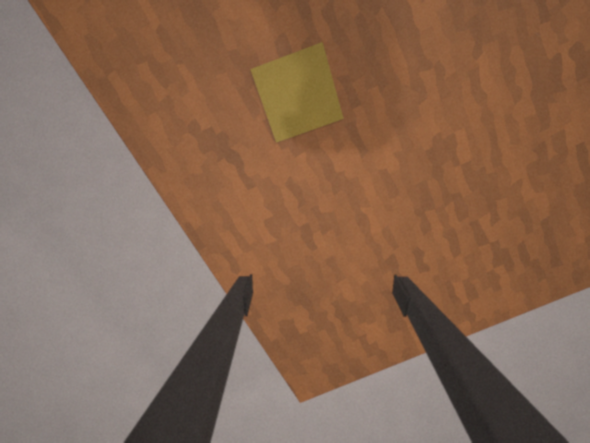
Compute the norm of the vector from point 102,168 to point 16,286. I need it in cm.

Approximately 64.3 cm

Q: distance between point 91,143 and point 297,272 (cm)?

Approximately 104.3 cm

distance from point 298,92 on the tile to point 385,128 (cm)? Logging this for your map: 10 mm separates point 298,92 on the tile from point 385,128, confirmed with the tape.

10 mm can't be right. It looks like about 10.3 cm.

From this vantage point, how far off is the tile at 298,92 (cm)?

Approximately 33.4 cm

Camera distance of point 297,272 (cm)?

Approximately 40.8 cm

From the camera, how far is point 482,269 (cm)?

Approximately 41.3 cm

